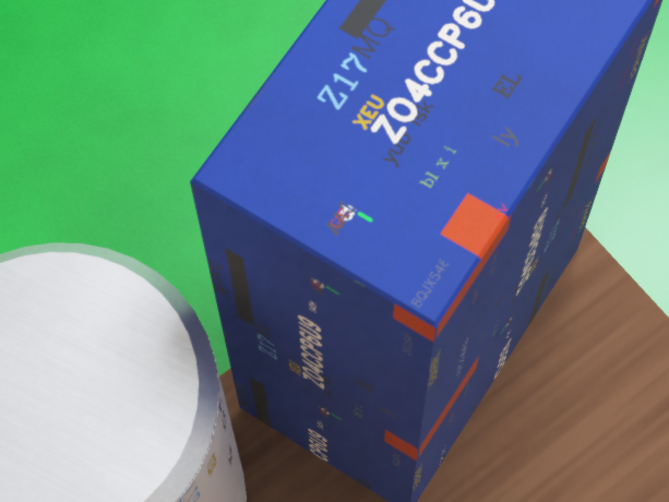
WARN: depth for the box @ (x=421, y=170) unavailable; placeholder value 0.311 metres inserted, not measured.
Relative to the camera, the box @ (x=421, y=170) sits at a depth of 0.317 metres.
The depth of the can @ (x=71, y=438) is 0.343 metres.
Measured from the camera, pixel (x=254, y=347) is 0.394 metres away.
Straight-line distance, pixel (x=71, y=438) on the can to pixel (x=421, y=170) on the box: 0.097 metres.
